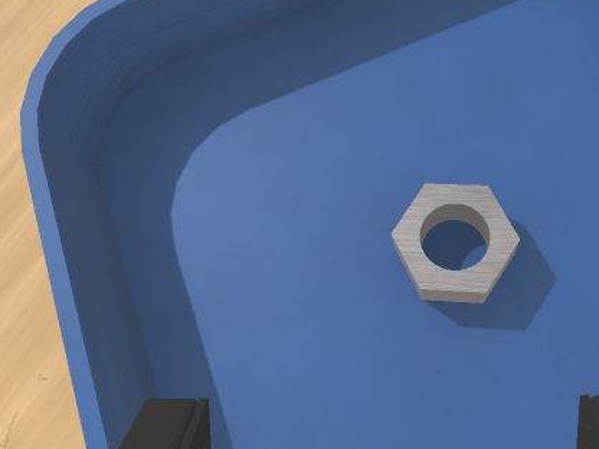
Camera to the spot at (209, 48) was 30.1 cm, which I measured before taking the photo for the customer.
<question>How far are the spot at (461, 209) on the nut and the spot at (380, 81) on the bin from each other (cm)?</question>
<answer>7</answer>
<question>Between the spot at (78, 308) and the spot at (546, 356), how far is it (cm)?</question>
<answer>15.9</answer>
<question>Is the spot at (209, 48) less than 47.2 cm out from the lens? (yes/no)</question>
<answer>yes</answer>
